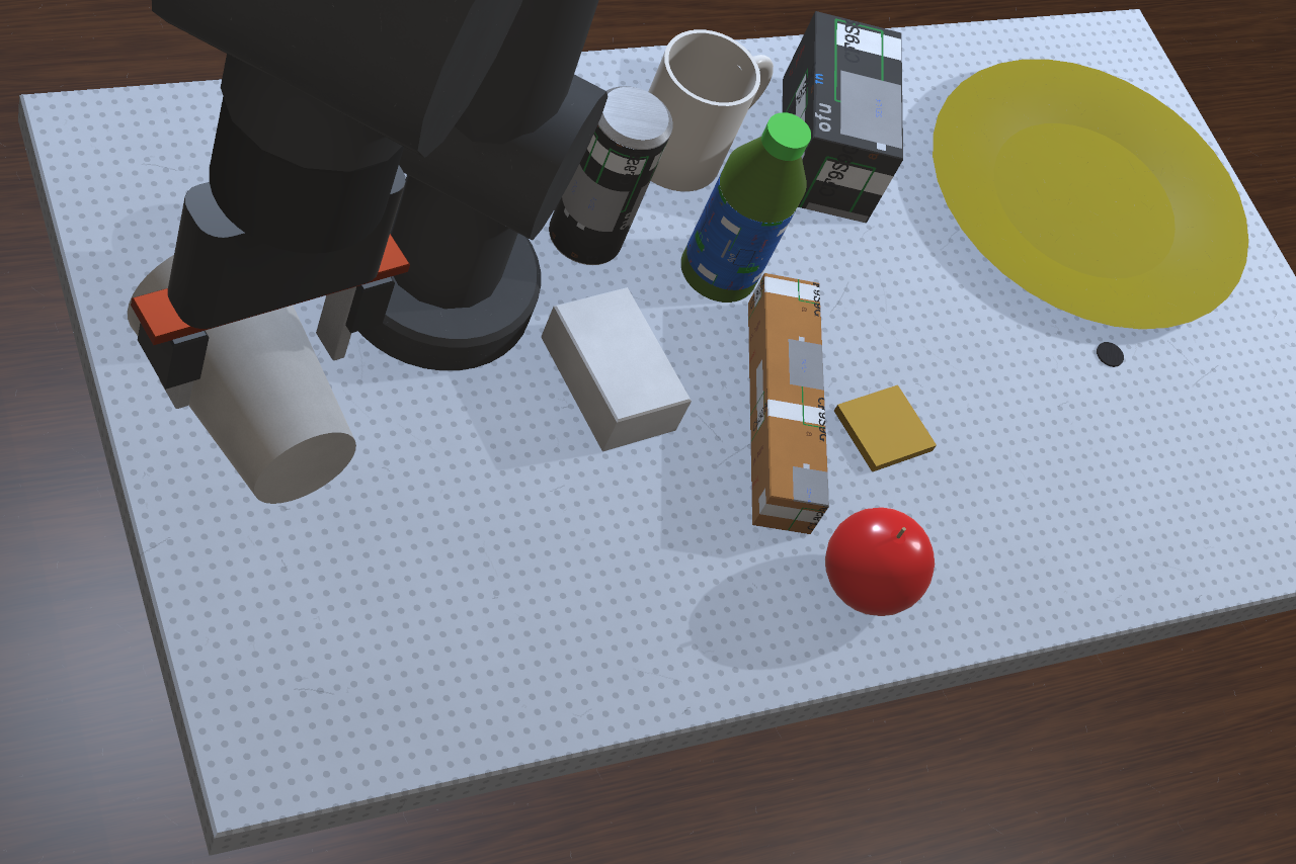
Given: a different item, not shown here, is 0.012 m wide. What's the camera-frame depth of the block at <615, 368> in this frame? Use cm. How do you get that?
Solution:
Physical size ≈ 6.6 cm
Edges: (570, 392), (658, 344)
Size in the image = √((658 - 570)² + (392 - 344)²) = 100 px
Focal length ≈ 2120 px
Distance from the camera = focal length · physical size / size in the image = 2120 · 6.6 / 100 = 139.9 cm
